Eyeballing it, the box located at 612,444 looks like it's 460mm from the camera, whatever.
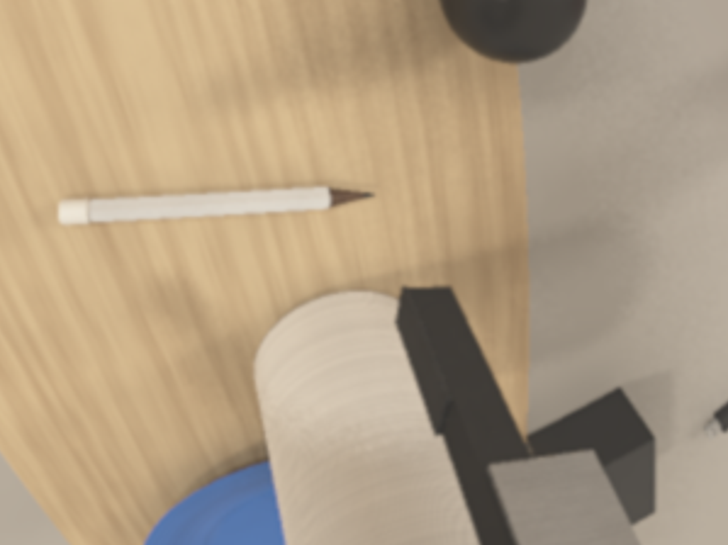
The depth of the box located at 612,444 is 321mm.
